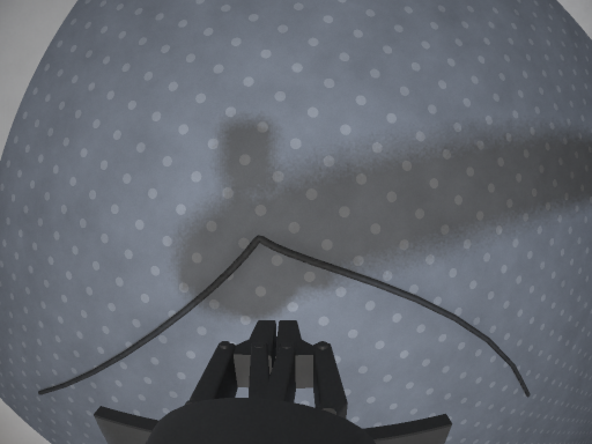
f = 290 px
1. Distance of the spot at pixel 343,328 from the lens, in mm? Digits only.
222
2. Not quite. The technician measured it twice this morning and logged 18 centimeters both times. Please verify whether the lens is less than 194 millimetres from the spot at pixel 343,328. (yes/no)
Yes
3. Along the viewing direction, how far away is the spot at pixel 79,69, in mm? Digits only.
158
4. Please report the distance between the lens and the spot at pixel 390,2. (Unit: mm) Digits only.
161
